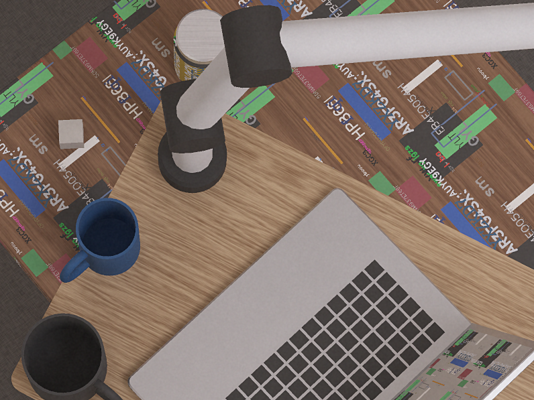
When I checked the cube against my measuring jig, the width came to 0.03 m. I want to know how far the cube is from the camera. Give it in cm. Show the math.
Real span ≈ 3.0 cm (from the question)
Opposite edges: (59, 134), (83, 133)
Apparent span = √((83 − 59)² + (134 − 133)²) = 24 px
Focal length ≈ 2420 px
Depth = focal length × real span ÷ apparent span = 2420 × 3.0 ÷ 24 = 302.5 cm
